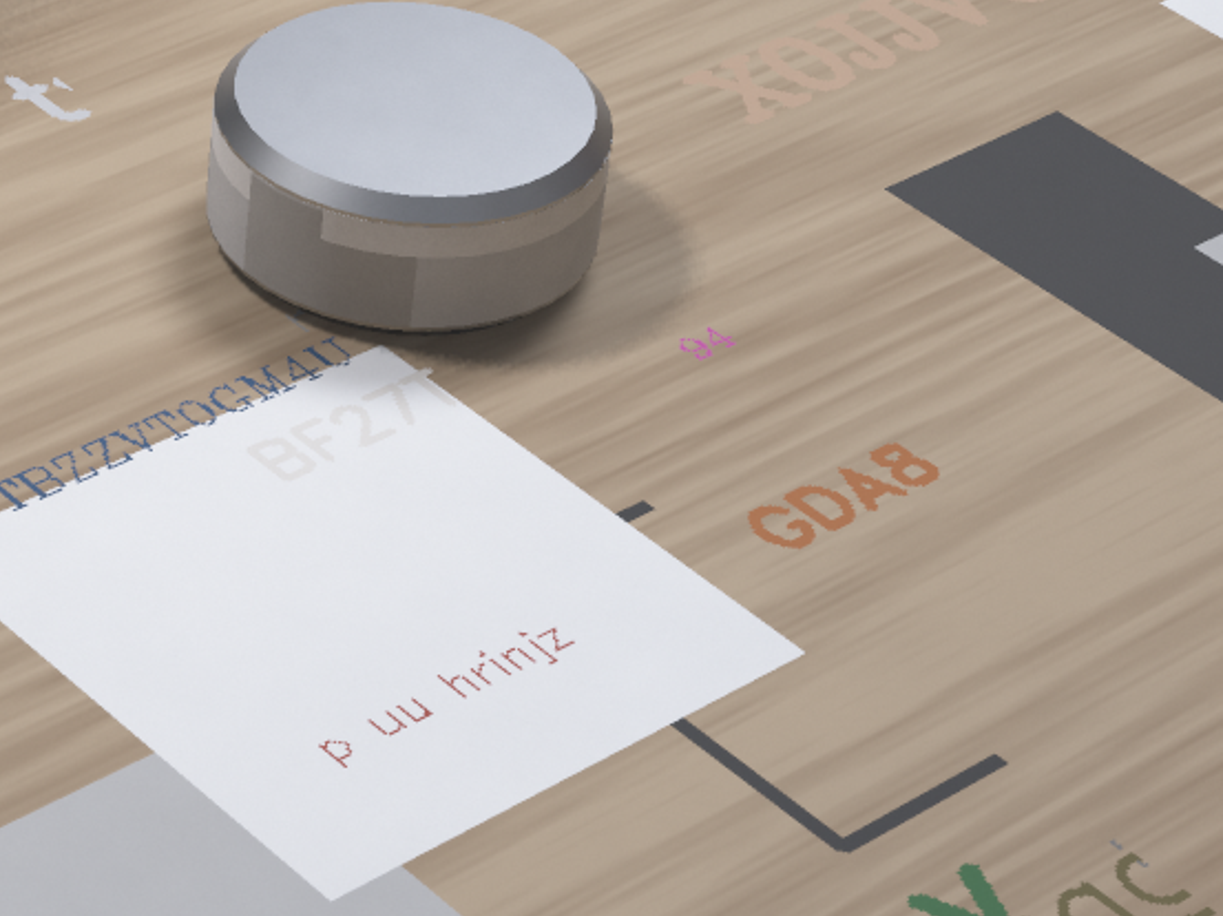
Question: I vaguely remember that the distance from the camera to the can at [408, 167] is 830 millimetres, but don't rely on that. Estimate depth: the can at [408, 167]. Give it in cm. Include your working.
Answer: Actual span ≈ 8.3 cm
Edges: (211, 152), (605, 185)
Span in pixels = √((605 - 211)² + (185 - 152)²) = 395 px
Focal length ≈ 4530 px
Distance = focal length · actual span / span in pixels = 4530 · 8.3 / 395 = 95.2 cm
